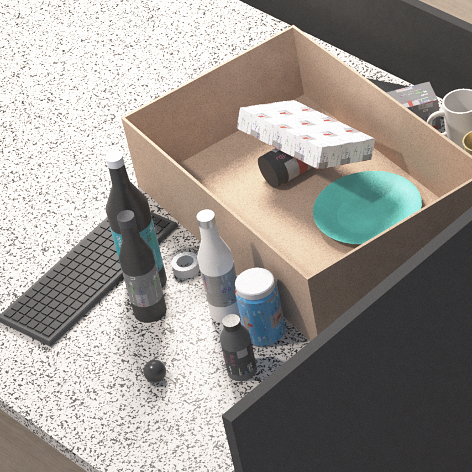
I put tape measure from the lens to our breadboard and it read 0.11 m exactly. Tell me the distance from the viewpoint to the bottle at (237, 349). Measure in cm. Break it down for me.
Physical size ≈ 5.1 cm
Endpoints: (222, 351), (252, 344)
Size in the image = √((252 - 222)² + (351 - 344)²) = 31 px
Focal length ≈ 1960 px
Distance = focal length × physical size / size in the image = 1960 × 5.1 / 31 = 322.5 cm
